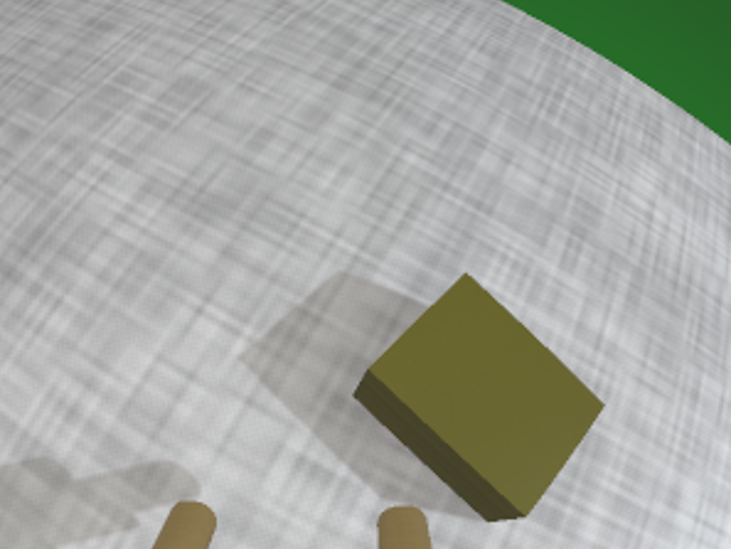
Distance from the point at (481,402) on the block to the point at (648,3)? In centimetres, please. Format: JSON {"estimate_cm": 242.2}
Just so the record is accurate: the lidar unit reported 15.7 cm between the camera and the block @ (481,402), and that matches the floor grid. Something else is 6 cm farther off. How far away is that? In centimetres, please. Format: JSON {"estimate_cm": 21.7}
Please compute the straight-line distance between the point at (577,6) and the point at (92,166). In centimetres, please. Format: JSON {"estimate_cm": 214.9}
